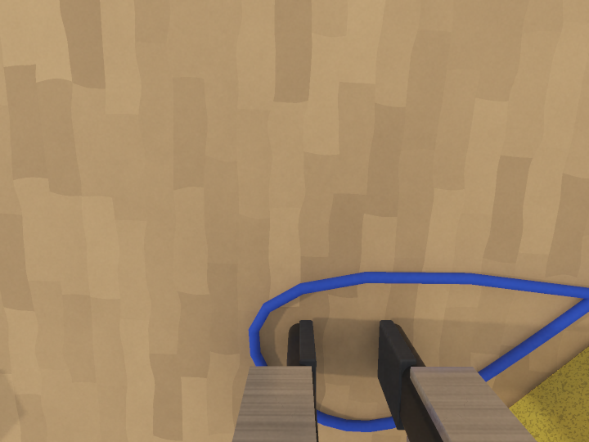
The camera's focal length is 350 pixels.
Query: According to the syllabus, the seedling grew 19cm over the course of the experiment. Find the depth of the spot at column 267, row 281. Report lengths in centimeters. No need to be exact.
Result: roughly 14cm
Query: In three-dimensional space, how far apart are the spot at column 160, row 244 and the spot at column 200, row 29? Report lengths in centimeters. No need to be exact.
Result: roughly 8cm
